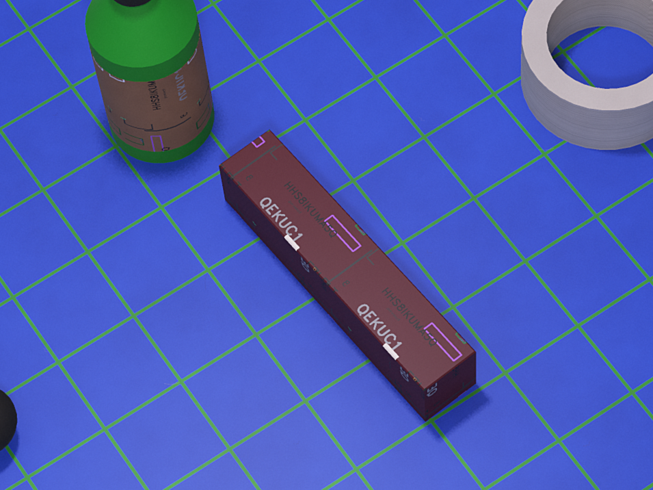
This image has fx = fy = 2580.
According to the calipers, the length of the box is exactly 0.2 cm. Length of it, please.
Roughly 0.2 m. The 0.2 cm figure must have the wrong number or unit.

